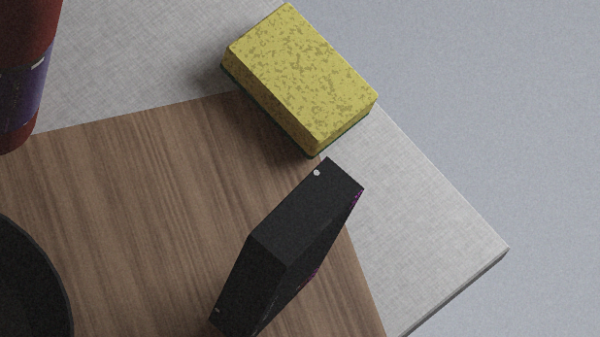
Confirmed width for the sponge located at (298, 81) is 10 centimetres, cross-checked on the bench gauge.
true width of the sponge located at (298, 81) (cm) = 10
